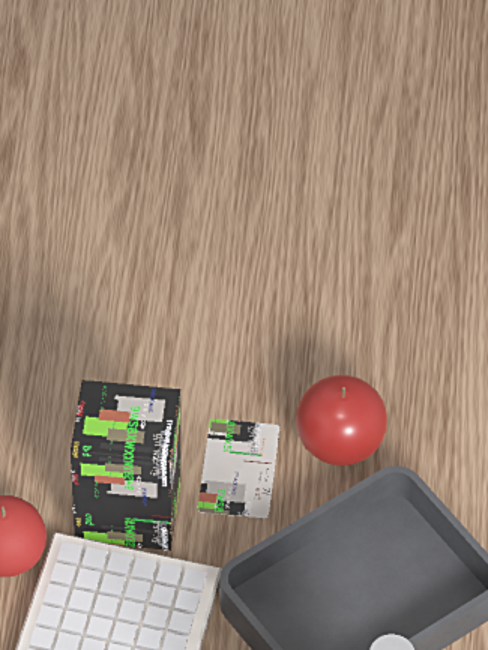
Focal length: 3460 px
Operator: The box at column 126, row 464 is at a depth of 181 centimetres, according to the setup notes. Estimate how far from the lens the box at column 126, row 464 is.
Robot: 181 centimetres.
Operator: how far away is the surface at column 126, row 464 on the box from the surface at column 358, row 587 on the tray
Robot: About 15 centimetres.
